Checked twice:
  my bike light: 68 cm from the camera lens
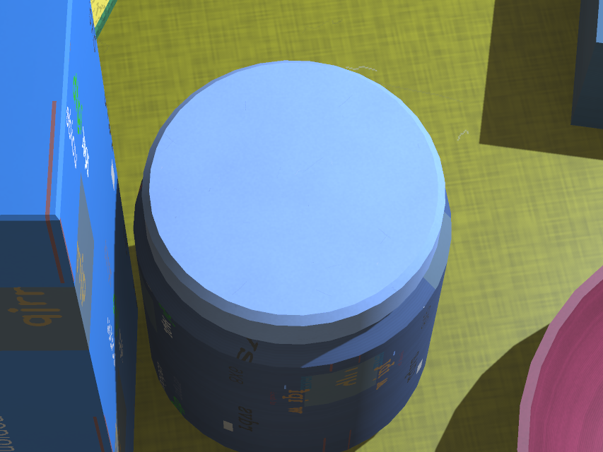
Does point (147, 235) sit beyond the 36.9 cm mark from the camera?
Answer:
Yes.
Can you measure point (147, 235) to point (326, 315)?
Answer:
About 5.3 cm.
